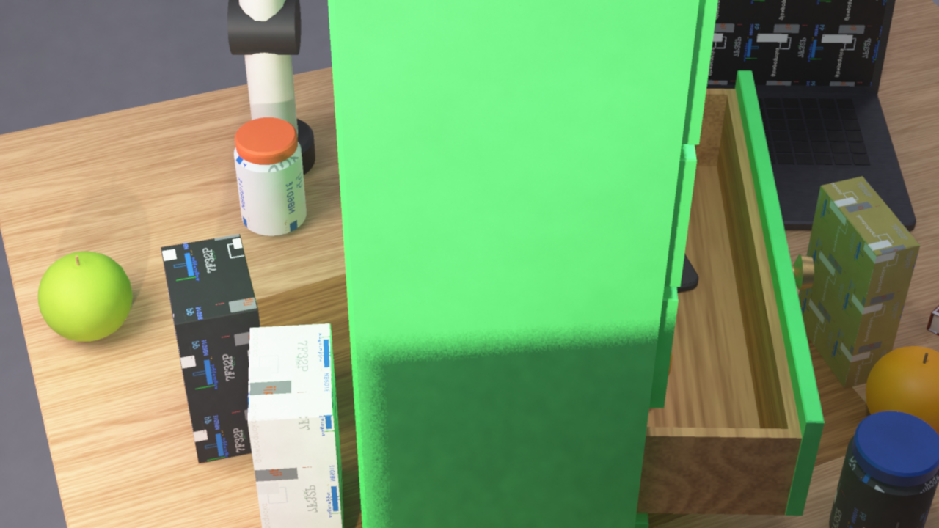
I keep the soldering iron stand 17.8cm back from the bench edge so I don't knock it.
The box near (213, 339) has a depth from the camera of 119.3cm.
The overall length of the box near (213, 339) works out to 18.4cm.
